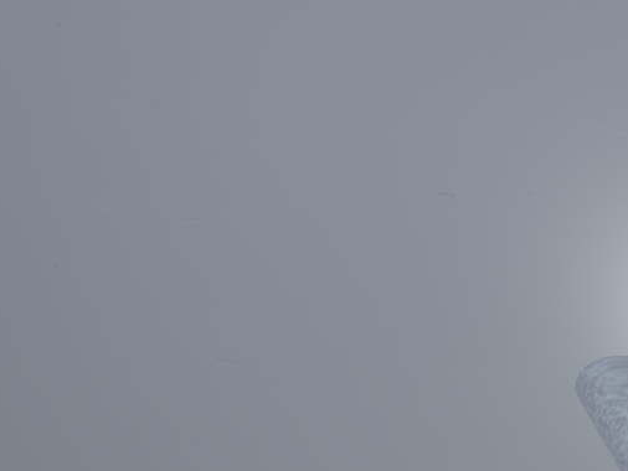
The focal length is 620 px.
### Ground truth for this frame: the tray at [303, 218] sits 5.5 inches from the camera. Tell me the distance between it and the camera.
5.5 inches

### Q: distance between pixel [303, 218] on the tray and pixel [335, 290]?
~0.8 inches

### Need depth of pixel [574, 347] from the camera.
~6 inches

